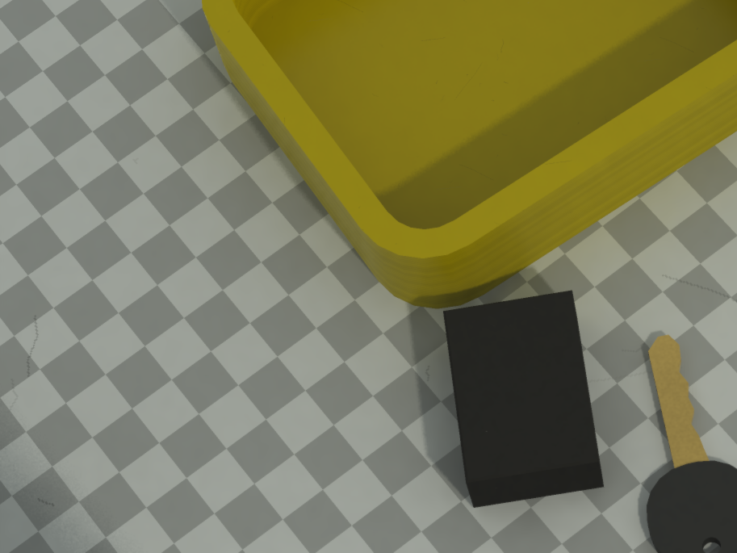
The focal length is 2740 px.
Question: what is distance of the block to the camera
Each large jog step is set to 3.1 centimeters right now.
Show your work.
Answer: True size ≈ 4.4 cm
Edge pixels: (506, 301), (537, 497)
Apparent size = √((537 − 506)² + (497 − 301)²) = 198 px
Distance = focal length × true size ÷ apparent size = 2740 × 4.4 ÷ 198 = 60.9 cm
